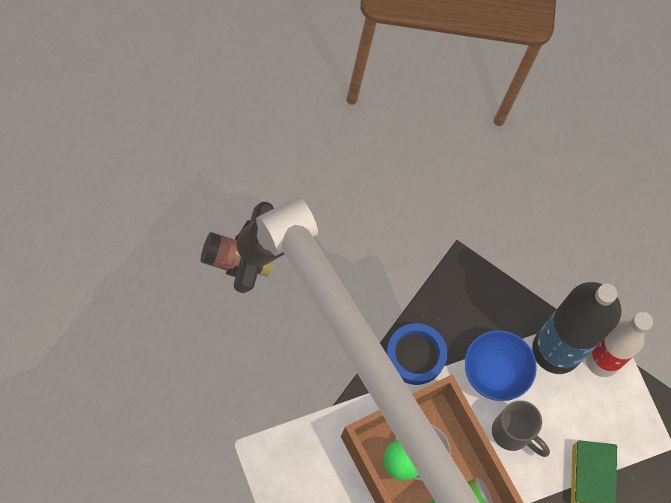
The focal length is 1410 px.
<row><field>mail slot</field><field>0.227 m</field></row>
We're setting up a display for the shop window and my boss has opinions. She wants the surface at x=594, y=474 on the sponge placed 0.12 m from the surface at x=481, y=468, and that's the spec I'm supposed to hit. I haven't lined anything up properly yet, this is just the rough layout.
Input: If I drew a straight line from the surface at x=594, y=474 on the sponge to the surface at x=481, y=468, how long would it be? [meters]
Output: Roughly 0.18 metres
